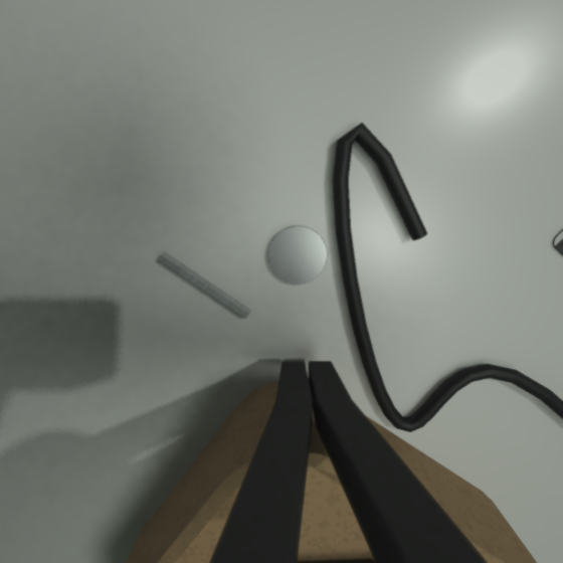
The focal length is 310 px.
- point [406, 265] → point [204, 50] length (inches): 3.9
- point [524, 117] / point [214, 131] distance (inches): 4.1
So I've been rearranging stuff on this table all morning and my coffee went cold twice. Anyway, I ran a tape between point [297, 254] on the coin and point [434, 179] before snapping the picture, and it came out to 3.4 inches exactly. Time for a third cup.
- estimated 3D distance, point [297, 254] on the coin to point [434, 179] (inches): 3.4
